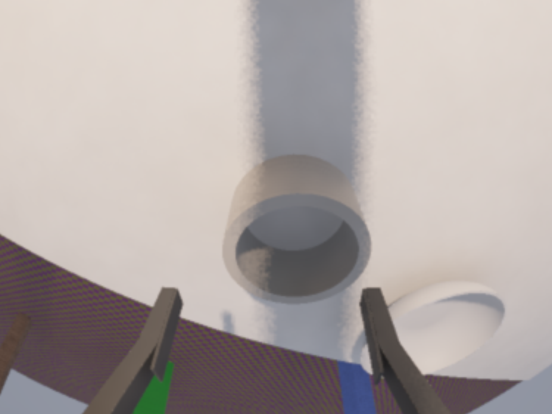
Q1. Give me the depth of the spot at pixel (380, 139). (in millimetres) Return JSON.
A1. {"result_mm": 197}

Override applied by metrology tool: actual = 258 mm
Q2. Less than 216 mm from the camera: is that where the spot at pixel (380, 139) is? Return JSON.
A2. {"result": false}

